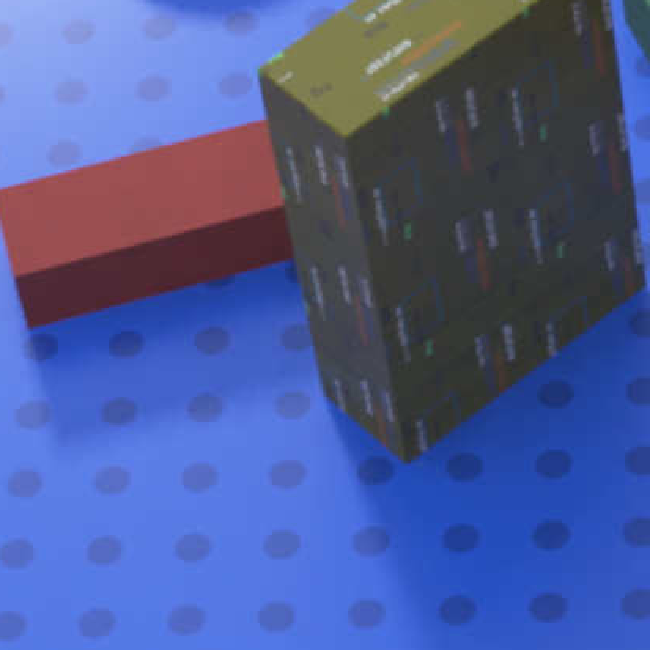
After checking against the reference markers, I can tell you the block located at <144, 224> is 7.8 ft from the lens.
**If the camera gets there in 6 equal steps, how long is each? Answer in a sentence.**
That would be 1.3 ft.

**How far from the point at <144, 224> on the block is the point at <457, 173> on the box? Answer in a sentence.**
I get 0.7 ft.

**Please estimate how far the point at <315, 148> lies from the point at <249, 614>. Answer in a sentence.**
It comes to 0.7 ft.

